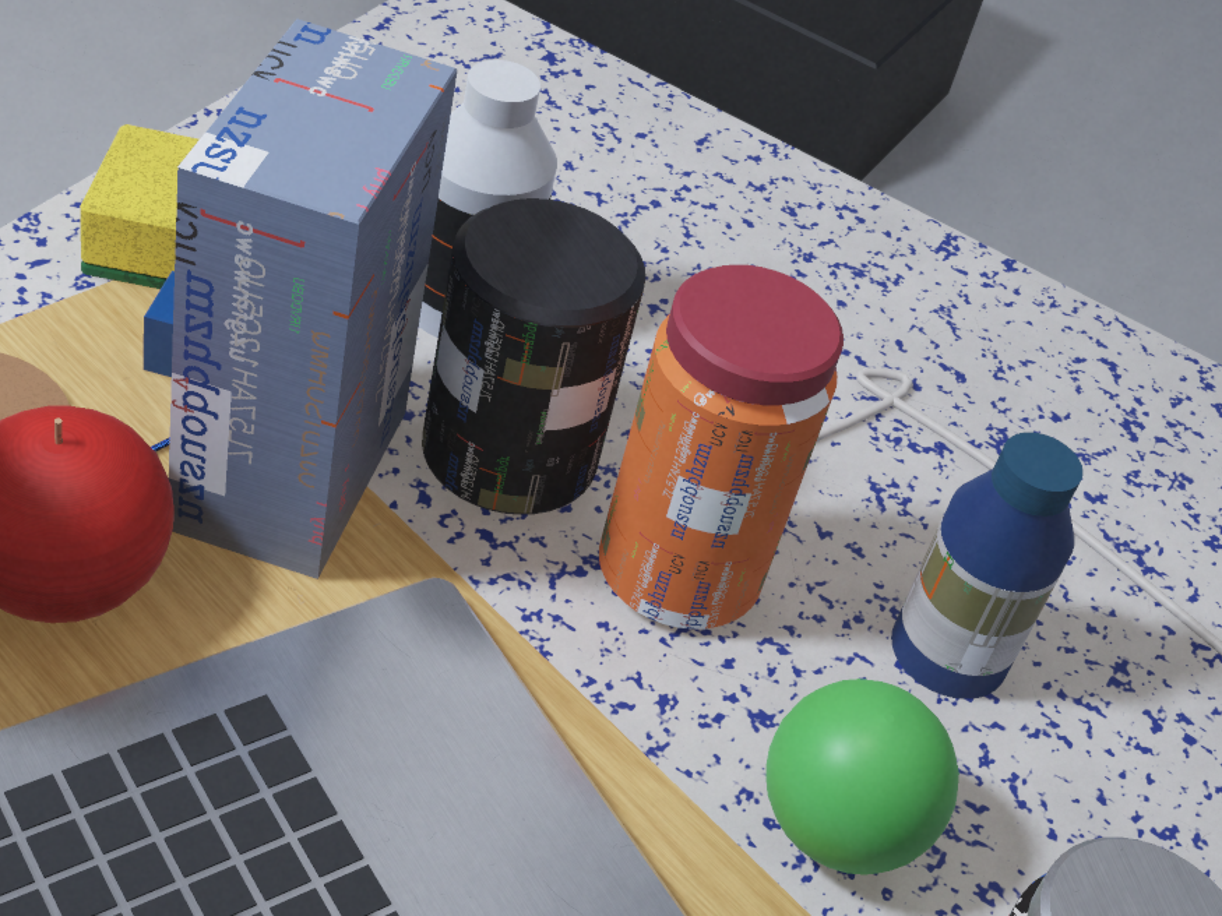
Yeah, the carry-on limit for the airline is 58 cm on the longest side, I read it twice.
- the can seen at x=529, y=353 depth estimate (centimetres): 67
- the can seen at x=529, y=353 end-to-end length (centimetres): 13
